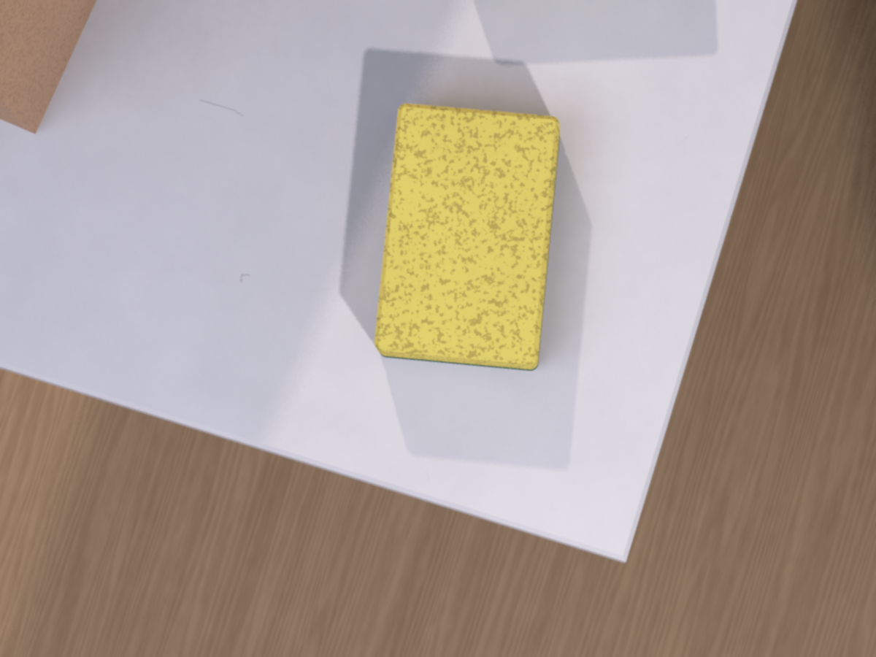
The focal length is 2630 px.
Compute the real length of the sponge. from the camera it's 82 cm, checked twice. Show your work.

Distance from the camera = 82.0 cm (as stated)
Edge pixels: (455, 364), (479, 109)
Size in pixels = √((479 - 455)² + (364 - 109)²) = 256 px
Real size = distance from the camera × size in pixels / focal length = 82.0 × 256 / 2630 = 8.0 cm
